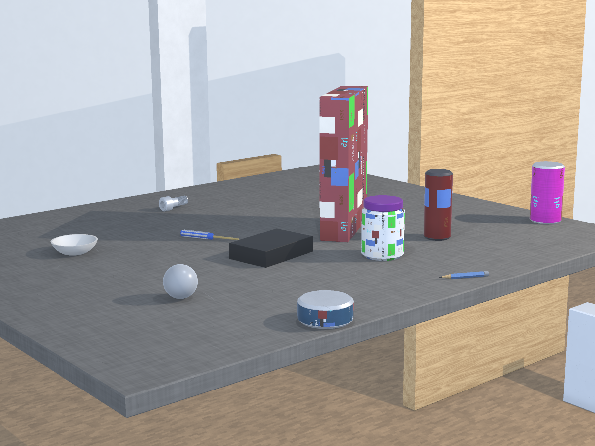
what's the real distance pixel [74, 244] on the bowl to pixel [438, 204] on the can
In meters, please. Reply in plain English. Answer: Around 0.7 metres.
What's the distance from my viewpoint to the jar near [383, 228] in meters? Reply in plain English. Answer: About 1.84 metres.
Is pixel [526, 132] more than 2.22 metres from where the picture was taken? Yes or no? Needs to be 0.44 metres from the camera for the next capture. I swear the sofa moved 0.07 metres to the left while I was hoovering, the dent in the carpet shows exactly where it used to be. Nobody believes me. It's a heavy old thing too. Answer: Yes
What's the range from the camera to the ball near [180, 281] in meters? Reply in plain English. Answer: 1.63 metres, roughly.
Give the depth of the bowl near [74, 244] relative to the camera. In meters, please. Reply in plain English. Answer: The camera is 1.95 metres from the bowl near [74, 244].
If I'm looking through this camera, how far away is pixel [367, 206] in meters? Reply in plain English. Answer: I'd say 1.85 metres.
